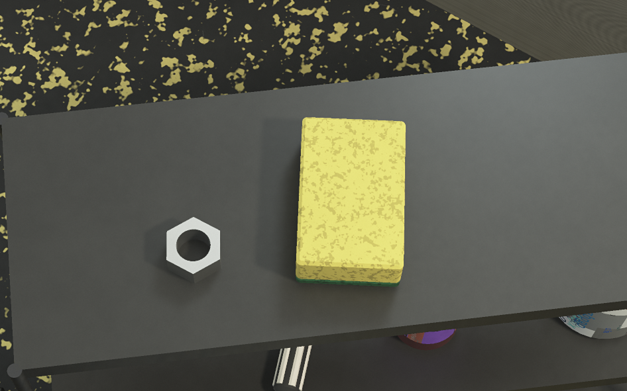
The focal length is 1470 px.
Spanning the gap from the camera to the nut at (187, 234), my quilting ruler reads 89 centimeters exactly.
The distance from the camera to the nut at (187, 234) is 89 centimeters.
